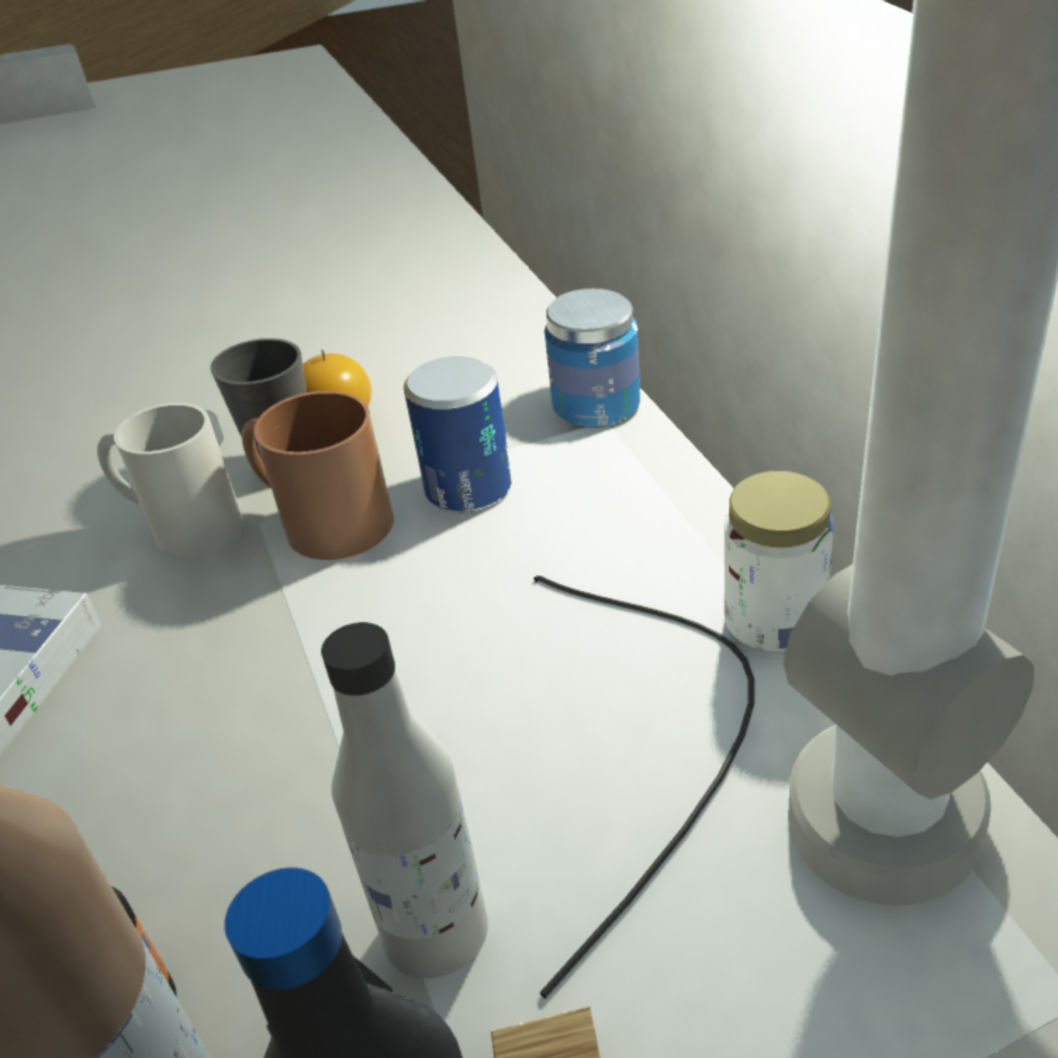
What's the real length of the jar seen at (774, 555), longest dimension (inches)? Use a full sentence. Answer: The span of the jar seen at (774, 555) along its longest direction is 5 inches.
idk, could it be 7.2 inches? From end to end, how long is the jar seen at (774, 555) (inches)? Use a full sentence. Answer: The span of the jar seen at (774, 555) along its longest direction is 5 inches.
